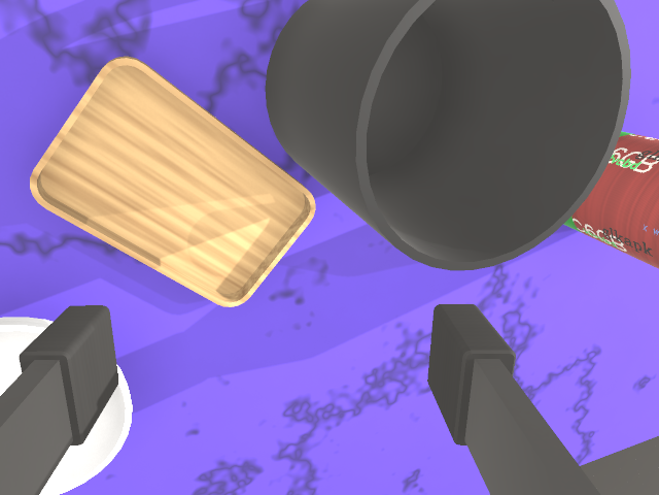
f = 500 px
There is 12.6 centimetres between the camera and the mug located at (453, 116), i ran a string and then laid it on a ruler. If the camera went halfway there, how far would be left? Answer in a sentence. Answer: Going by the figure you gave, it's 6.3 centimetres.
